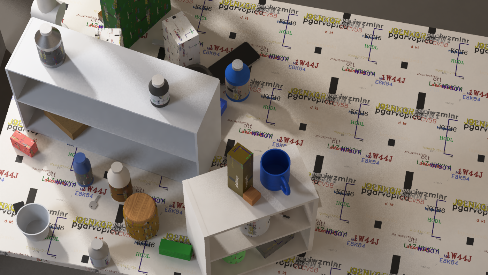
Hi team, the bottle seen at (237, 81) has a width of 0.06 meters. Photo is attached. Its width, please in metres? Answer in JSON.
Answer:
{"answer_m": 0.06}
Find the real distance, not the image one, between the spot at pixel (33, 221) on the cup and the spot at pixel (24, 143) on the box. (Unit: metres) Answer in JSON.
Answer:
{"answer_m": 0.19}
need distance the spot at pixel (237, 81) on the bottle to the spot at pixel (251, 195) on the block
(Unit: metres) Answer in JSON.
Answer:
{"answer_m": 0.47}
